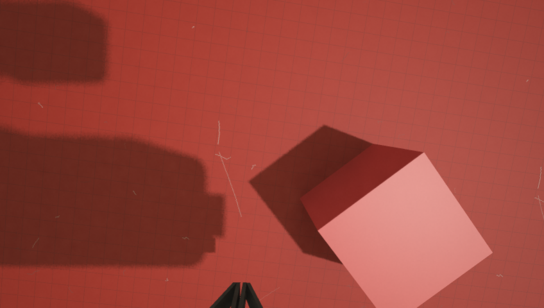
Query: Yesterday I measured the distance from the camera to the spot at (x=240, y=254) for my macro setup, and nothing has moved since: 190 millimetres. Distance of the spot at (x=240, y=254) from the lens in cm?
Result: 19 centimeters
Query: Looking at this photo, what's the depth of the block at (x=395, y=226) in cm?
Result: 13.2 centimeters
